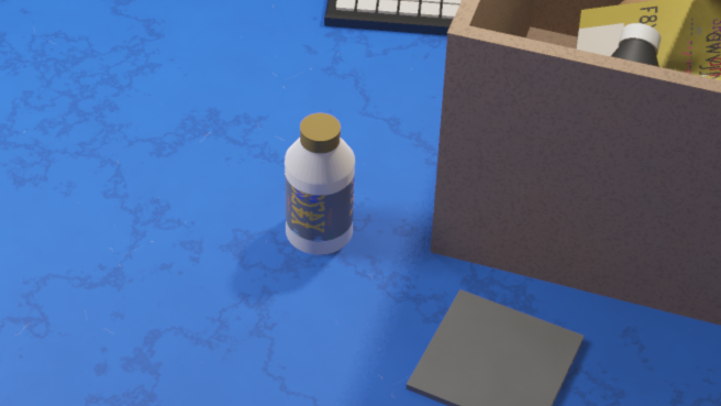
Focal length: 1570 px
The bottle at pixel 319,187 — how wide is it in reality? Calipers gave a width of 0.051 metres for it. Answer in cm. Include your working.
Real size = 5.1 cm (given)
So the width is 5.1 cm.
